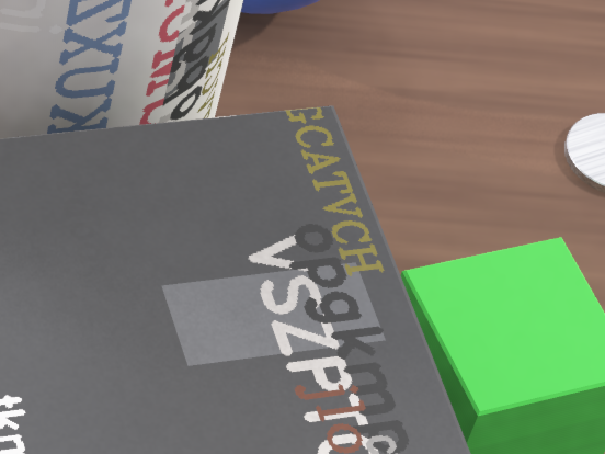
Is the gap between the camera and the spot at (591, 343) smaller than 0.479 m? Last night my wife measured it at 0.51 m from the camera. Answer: no
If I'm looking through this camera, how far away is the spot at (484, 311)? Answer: 0.51 m
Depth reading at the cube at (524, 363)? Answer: 0.504 m
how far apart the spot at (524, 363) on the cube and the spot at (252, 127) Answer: 0.085 m
